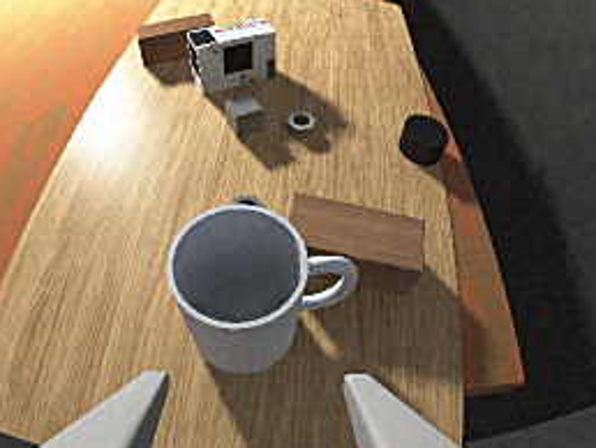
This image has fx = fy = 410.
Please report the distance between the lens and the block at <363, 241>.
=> Maybe 289 mm.
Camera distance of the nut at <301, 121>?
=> The depth is 409 mm.
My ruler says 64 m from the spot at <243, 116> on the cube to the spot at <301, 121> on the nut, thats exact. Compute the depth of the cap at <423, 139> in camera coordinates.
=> Somewhere near 378 mm.
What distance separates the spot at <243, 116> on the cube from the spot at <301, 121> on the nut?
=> About 64 mm, going by the photo. Is 64 m a typo?
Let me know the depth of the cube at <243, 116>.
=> Roughly 375 mm.
